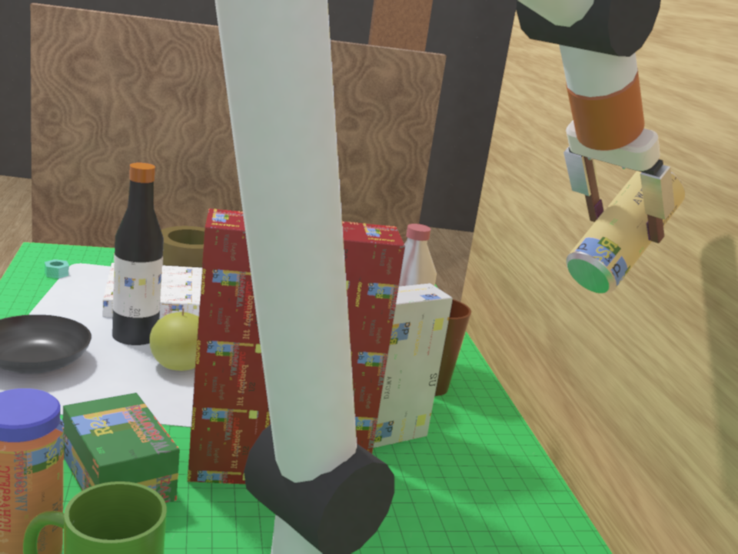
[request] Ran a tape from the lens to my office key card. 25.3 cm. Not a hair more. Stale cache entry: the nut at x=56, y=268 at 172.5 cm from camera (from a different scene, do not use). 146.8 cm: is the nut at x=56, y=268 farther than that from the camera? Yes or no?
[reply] no
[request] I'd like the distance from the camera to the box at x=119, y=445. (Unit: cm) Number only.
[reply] 77.1
